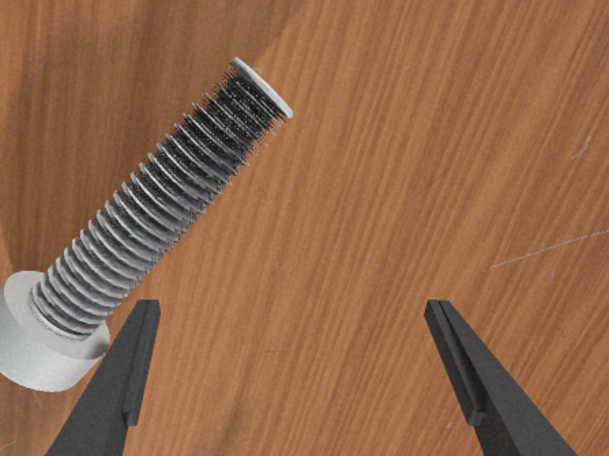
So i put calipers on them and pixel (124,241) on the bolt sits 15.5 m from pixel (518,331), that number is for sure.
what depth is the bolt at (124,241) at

11.1 centimetres

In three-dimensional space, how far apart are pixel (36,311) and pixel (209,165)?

5.5 centimetres

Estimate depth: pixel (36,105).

11.5 centimetres

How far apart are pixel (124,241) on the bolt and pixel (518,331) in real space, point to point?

It looks closer to 15.5 centimetres, so I'd double-check that 15.5 m.

